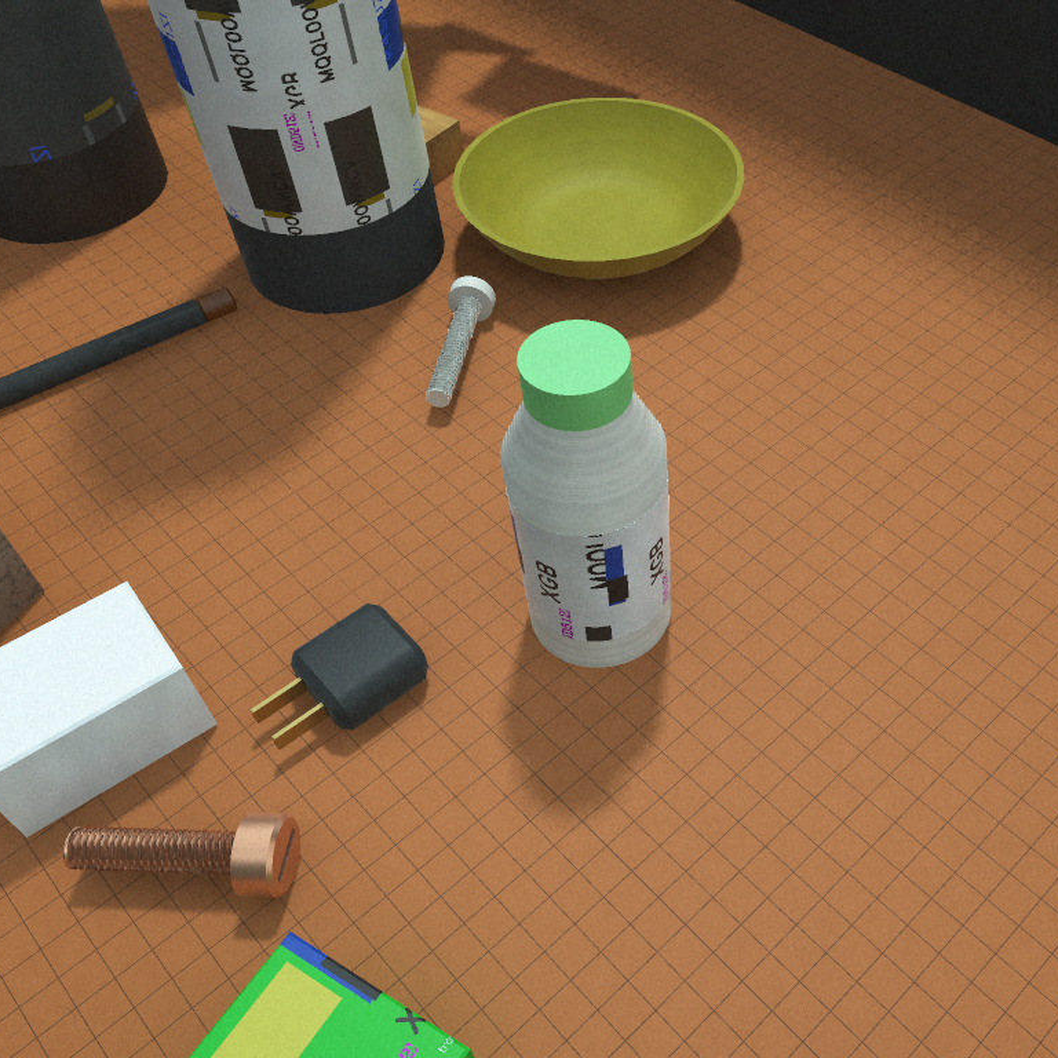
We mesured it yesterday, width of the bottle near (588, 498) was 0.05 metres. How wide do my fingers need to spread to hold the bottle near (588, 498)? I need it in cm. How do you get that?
Physical span = 5.0 cm (as stated)
No estimate is needed, so the answer is 5.0 cm.
